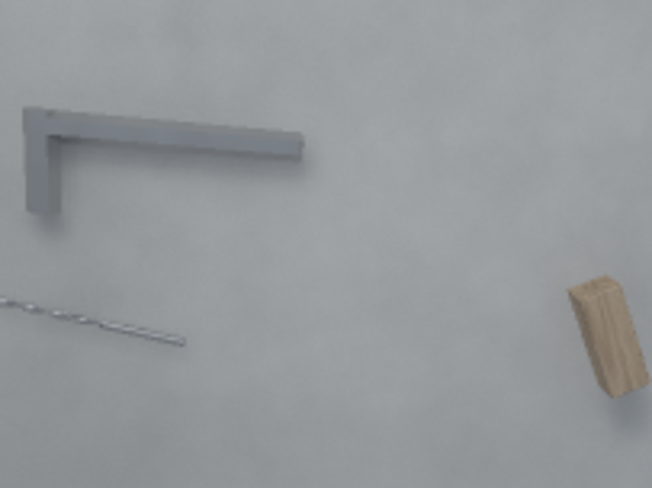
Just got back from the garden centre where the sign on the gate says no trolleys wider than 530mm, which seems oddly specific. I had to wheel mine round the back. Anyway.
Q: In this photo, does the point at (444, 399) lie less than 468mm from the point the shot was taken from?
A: yes
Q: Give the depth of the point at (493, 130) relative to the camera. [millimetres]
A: 345mm
